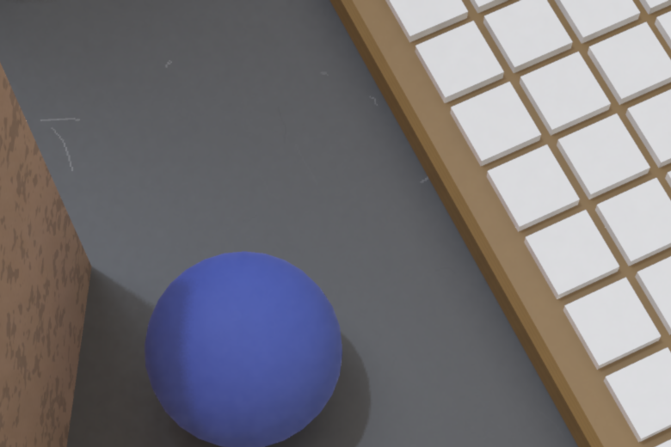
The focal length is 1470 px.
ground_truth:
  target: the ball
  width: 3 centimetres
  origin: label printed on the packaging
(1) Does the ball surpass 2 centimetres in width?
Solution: yes
